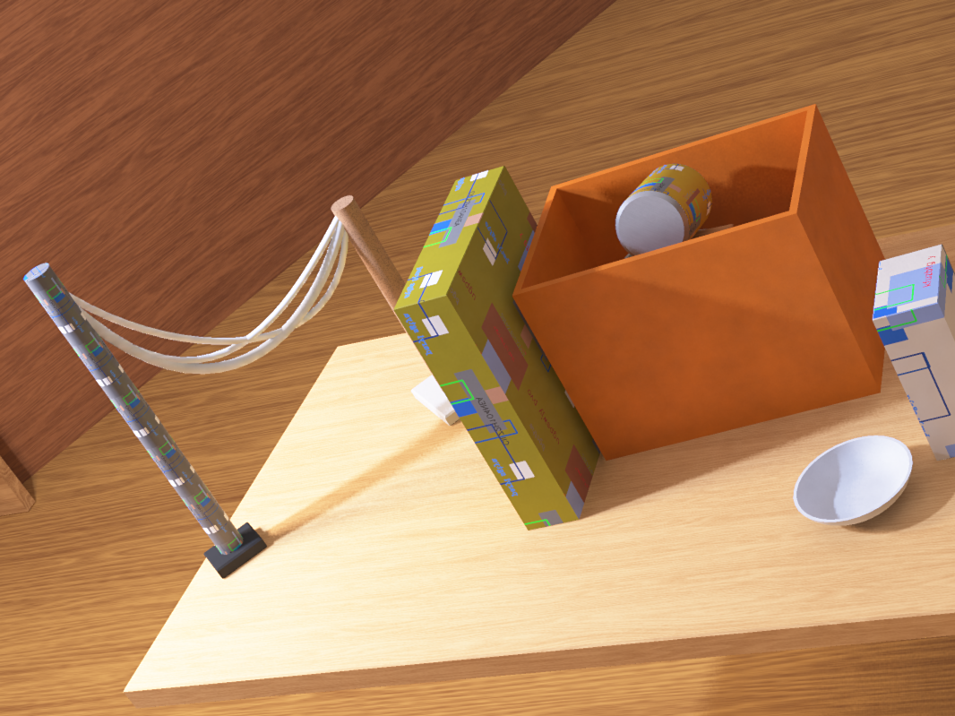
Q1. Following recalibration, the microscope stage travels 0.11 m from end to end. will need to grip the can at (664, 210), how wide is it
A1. About 0.07 m.

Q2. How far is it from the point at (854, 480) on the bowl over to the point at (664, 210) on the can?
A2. About 0.32 m.

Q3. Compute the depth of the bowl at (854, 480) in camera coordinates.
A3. About 1.85 m.

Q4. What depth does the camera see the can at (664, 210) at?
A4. About 1.93 m.

